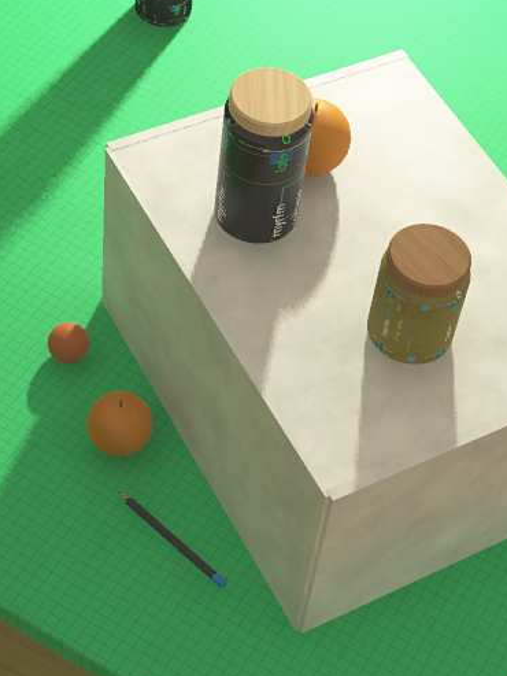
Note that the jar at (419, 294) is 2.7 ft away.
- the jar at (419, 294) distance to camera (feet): 2.7
